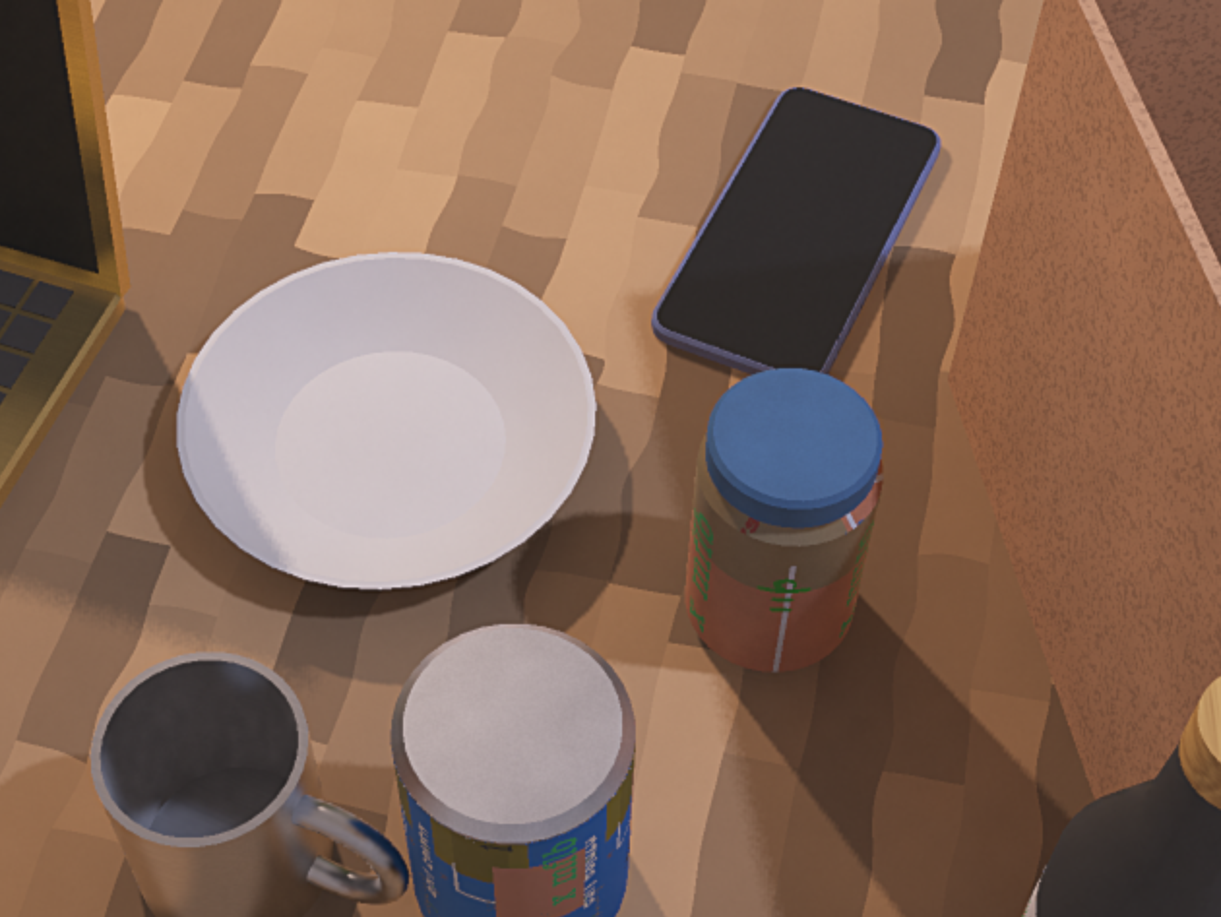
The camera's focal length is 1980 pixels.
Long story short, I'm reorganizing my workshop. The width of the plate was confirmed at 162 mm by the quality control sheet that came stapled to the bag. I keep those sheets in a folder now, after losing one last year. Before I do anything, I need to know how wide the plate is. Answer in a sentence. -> In reality, the plate is 162 mm wide.
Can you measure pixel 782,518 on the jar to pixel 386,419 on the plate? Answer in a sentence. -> The Euclidean distance from pixel 782,518 on the jar to pixel 386,419 on the plate measures 207 mm.
